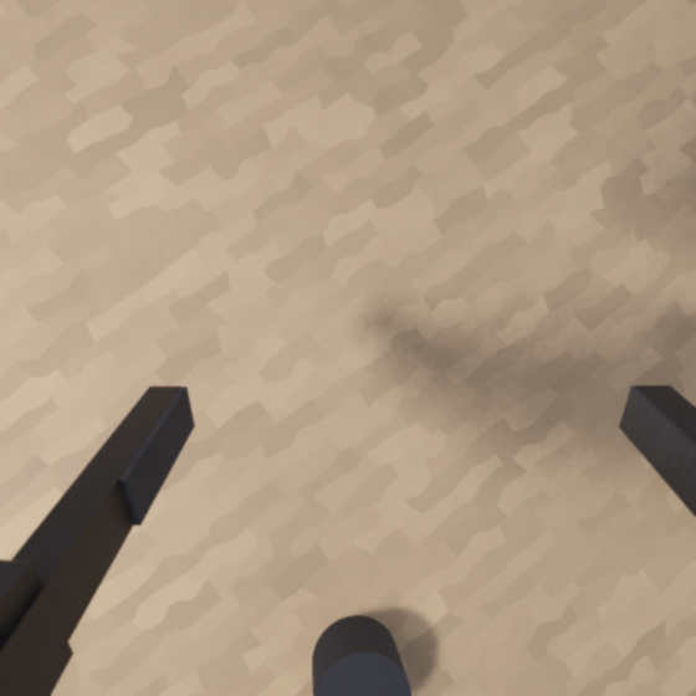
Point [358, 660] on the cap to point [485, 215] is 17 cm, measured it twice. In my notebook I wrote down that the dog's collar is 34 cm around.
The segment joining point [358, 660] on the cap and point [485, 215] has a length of 17 cm.
